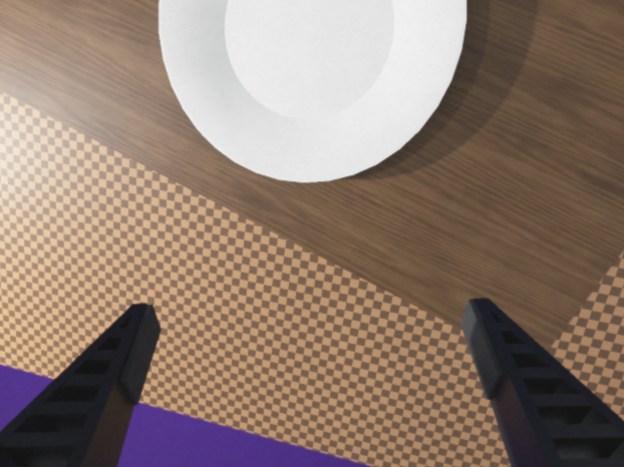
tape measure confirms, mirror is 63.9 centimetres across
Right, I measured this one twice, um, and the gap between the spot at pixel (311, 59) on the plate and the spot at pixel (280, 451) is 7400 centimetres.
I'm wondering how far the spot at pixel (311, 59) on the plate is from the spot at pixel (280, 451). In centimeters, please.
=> It looks closer to 149.4 centimetres, so I'd double-check that 7400 centimetres.
